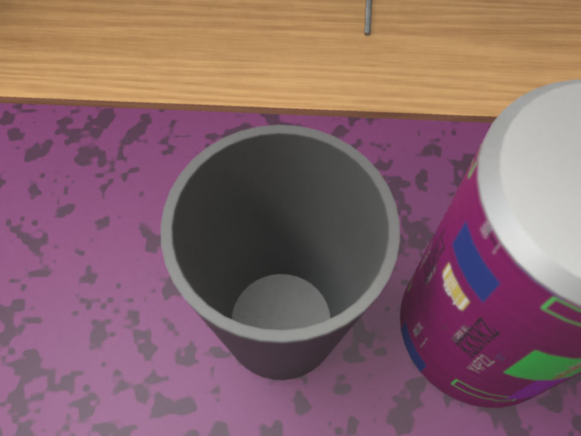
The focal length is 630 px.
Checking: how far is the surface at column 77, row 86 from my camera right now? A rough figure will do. 12in.
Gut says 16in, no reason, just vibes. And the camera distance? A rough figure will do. 12in.
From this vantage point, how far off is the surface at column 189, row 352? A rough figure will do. 10in.
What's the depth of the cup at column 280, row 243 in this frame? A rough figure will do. 10in.
